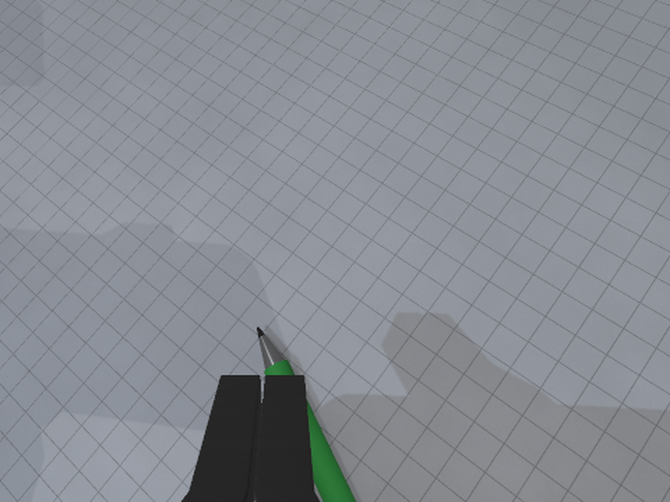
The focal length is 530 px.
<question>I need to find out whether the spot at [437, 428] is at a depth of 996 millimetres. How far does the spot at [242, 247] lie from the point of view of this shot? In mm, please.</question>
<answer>241 millimetres</answer>
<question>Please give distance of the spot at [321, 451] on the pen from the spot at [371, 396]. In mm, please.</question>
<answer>29 millimetres</answer>
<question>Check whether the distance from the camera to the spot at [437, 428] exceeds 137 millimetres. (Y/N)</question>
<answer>Y</answer>
